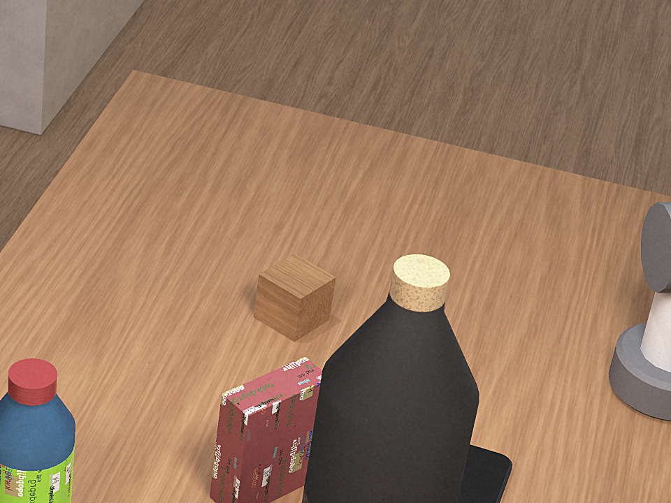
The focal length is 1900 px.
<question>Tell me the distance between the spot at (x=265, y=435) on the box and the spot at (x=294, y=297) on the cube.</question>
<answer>about 7.8 inches</answer>
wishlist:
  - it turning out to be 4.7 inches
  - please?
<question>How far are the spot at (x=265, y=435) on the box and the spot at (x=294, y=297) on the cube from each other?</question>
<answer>about 7.8 inches</answer>
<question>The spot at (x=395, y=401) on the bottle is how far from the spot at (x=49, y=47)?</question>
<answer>about 88 inches</answer>
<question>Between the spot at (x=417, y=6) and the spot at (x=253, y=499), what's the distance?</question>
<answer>about 102.4 inches</answer>
